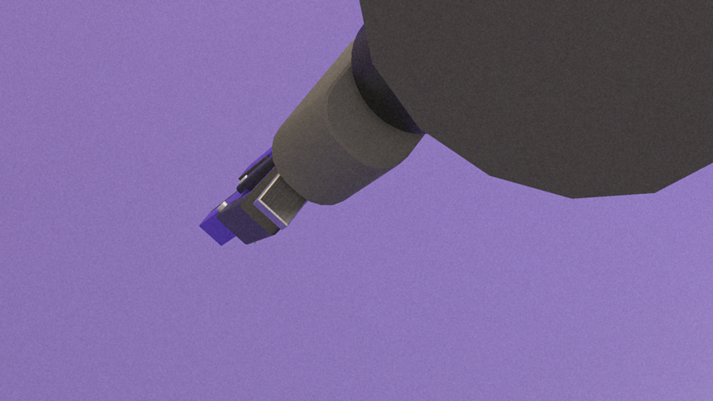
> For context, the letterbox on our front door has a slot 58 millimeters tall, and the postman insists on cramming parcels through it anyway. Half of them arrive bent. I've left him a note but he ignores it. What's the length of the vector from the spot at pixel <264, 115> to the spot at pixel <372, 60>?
662 millimeters
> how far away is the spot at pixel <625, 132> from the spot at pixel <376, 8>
71 millimeters
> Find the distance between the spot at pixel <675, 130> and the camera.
386 millimeters
